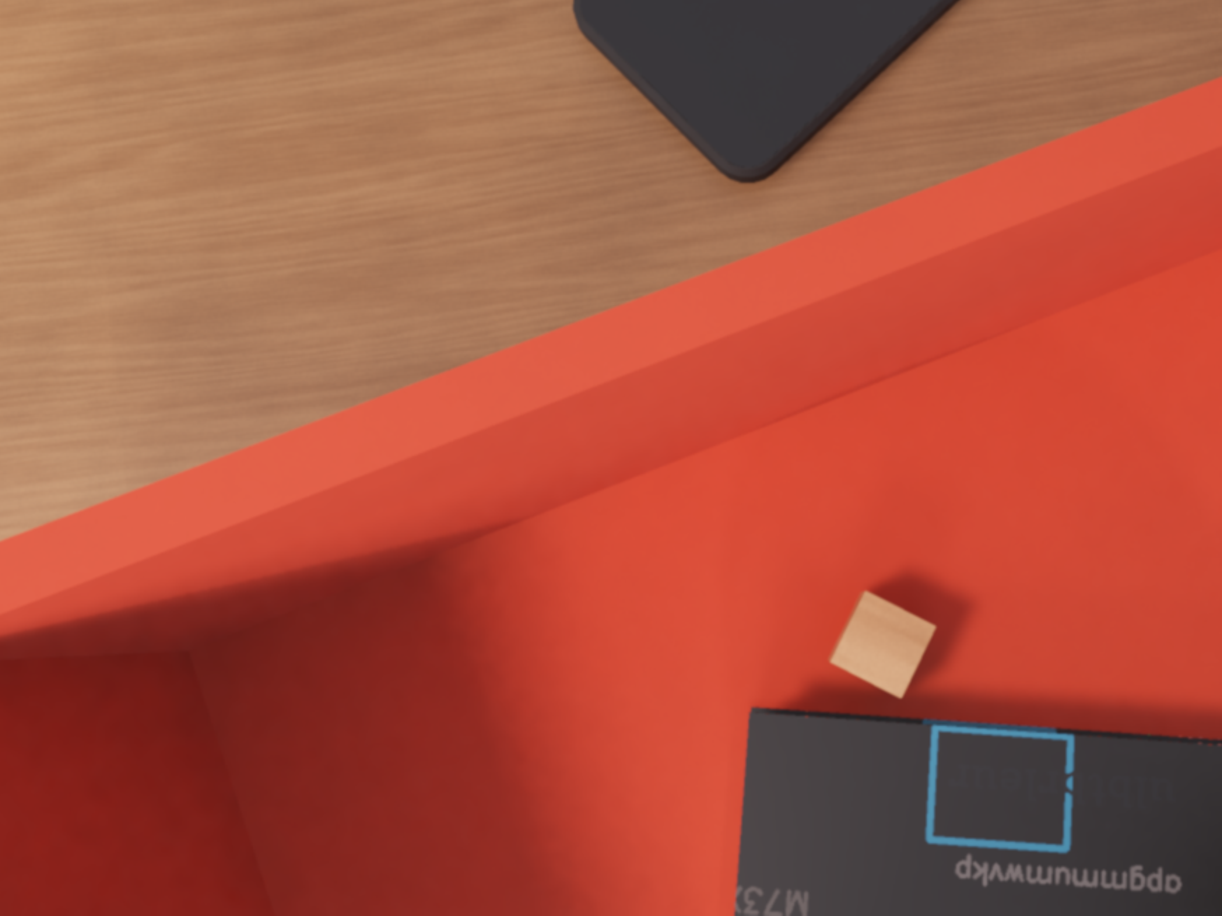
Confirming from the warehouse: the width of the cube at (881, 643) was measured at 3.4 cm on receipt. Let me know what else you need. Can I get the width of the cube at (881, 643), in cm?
According to the information above, 3.4 cm.
